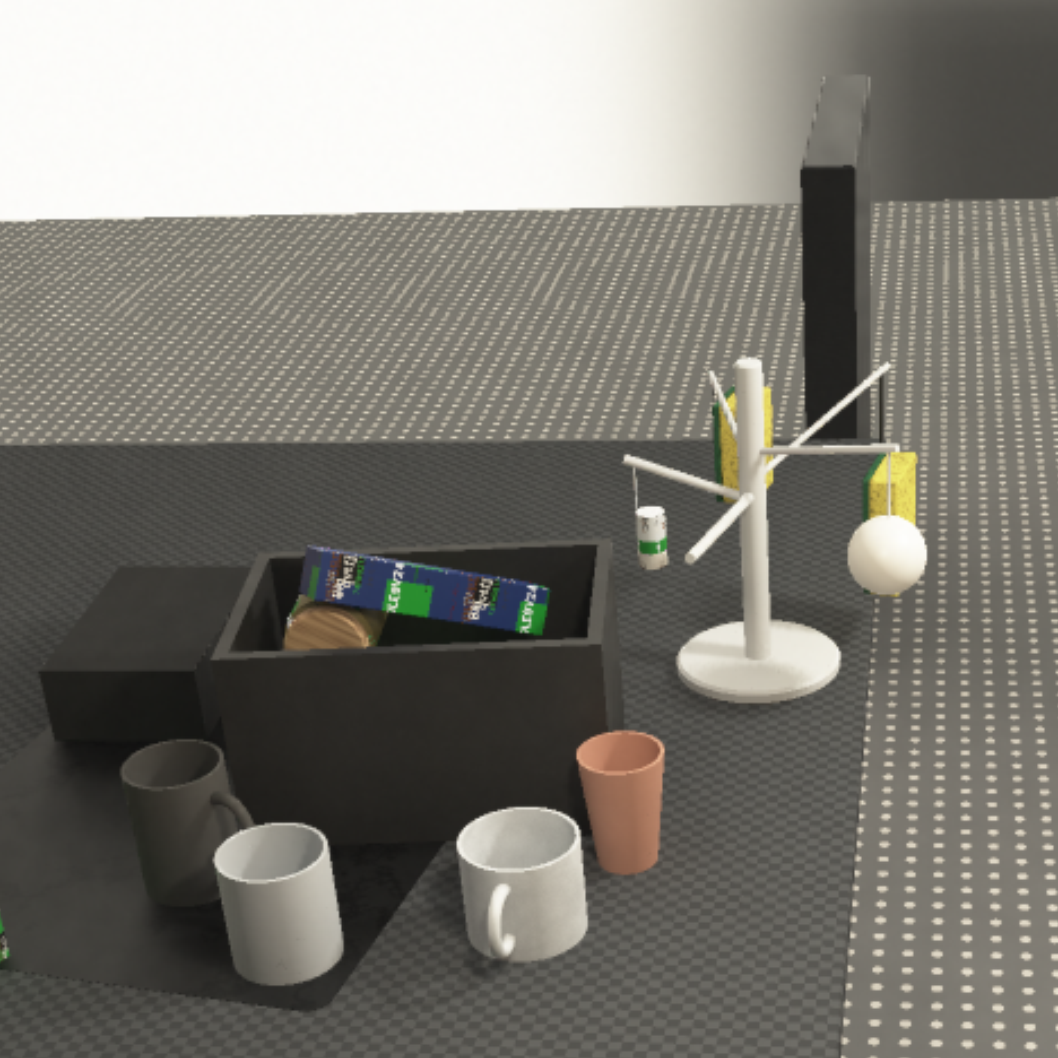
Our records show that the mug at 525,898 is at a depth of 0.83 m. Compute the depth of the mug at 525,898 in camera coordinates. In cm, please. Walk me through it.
Depth ≈ 83.0 cm, as given
There's nothing to calculate: the depth is 83.0 cm.
